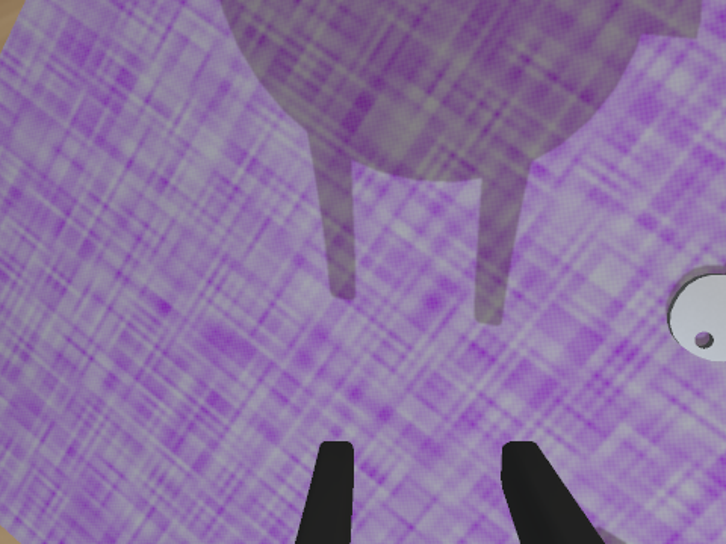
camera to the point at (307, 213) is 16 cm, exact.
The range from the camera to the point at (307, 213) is 16 cm.
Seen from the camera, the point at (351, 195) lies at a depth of 15.6 cm.
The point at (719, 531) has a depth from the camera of 14.4 cm.
